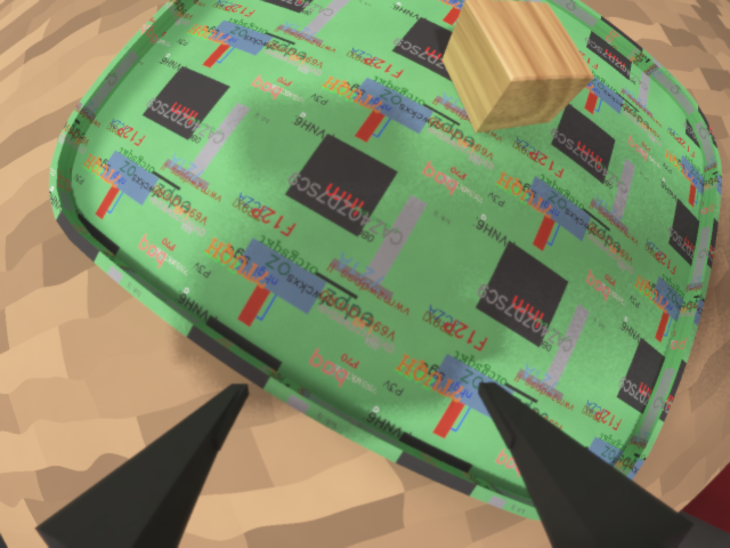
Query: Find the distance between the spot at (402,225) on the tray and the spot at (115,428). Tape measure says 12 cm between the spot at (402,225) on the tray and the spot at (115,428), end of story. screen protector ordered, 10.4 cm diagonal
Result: You said it's 12 cm.
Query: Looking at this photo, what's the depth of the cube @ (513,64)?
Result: Depth: 8.3 cm.
